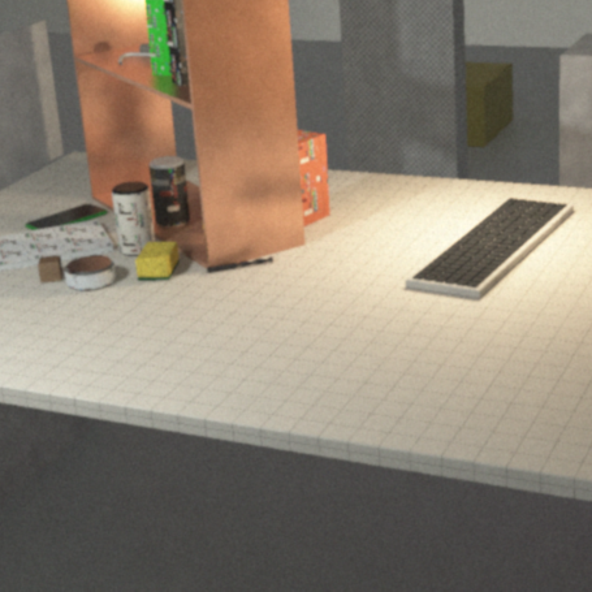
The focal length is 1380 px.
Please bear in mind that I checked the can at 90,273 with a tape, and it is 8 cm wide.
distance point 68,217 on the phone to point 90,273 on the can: 37 cm
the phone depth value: 257 cm
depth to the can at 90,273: 223 cm
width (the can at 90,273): 8 cm
